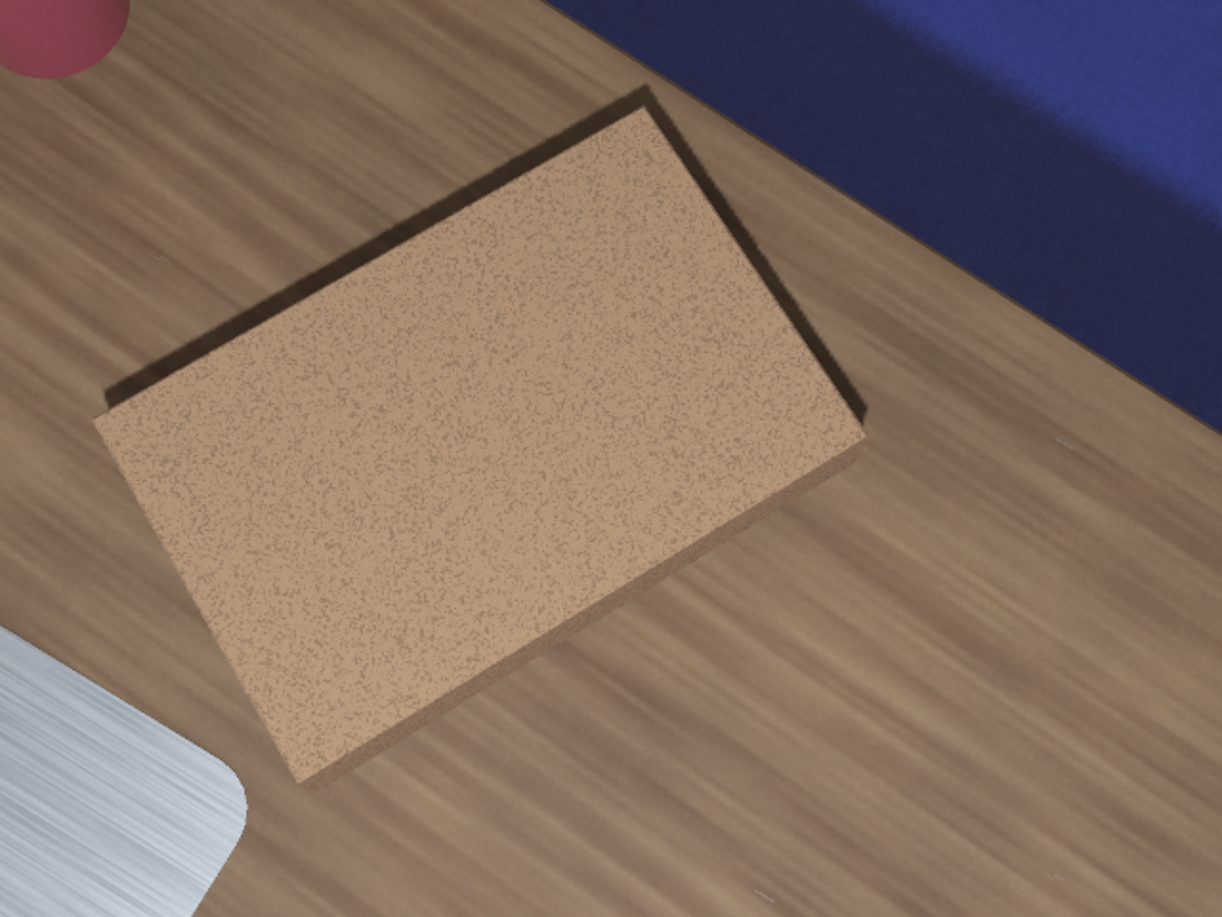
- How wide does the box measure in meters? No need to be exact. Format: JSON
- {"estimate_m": 0.12}
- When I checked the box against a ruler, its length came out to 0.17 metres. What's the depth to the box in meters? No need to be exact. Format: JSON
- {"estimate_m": 0.47}
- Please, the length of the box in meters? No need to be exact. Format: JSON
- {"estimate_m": 0.17}
